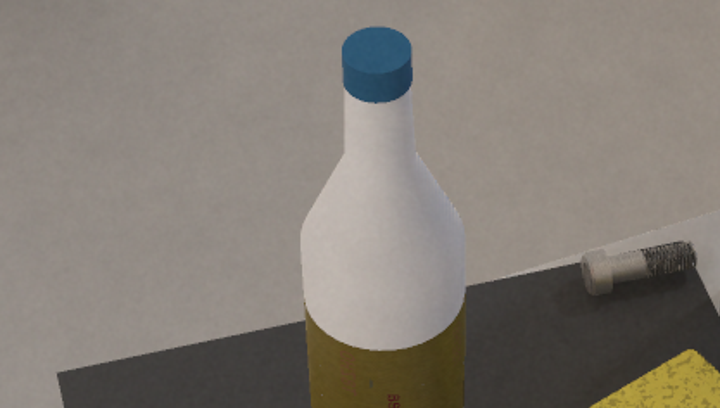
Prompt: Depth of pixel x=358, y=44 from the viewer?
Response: Roughly 101.3 cm from the viewpoint.

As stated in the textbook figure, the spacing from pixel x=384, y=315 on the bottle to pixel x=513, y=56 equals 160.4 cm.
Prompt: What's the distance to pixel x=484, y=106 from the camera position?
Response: It's 260 cm away.

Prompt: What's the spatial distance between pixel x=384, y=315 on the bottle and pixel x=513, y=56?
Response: From what you told me, 160.4 cm.

